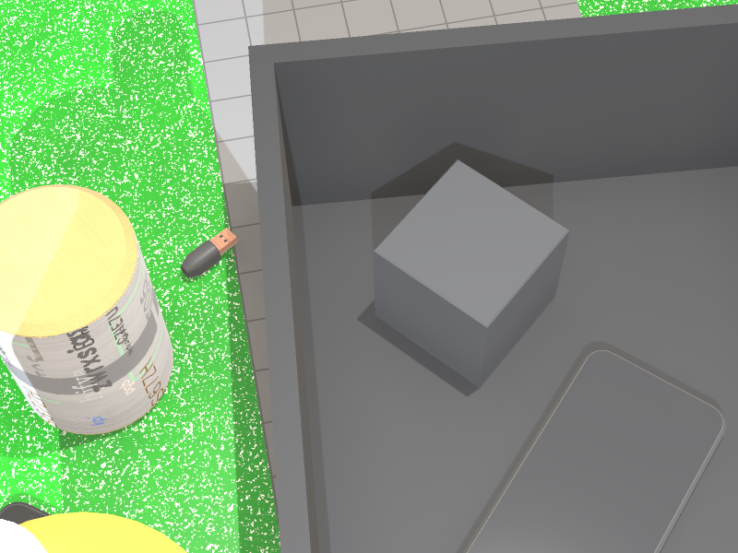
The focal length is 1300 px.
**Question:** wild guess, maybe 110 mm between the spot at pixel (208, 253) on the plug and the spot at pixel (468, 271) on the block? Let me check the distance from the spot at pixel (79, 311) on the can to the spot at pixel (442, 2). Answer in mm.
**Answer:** 321 mm

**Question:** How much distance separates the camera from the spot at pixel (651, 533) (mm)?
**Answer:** 577 mm

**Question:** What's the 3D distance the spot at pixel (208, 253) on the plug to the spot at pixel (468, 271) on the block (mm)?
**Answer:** 144 mm

